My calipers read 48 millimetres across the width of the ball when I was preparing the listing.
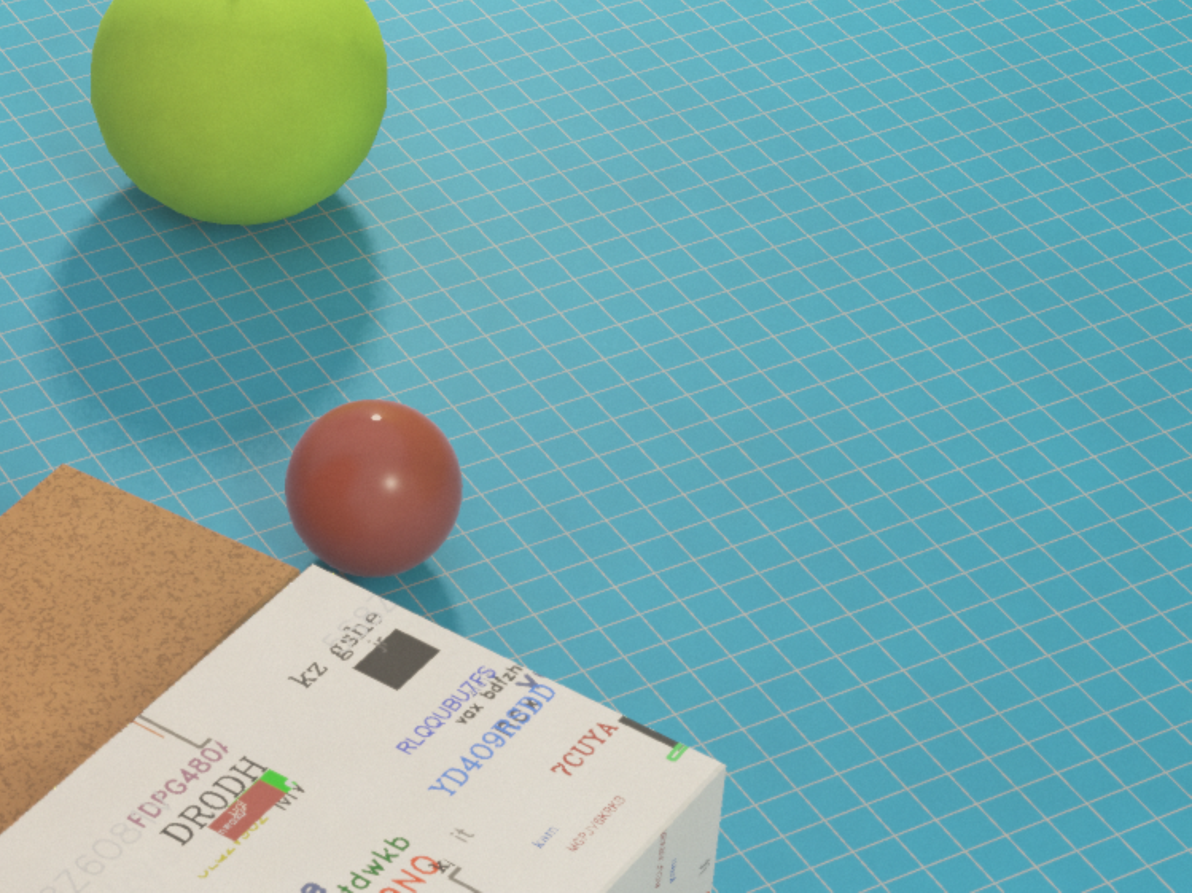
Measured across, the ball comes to 48 millimetres.
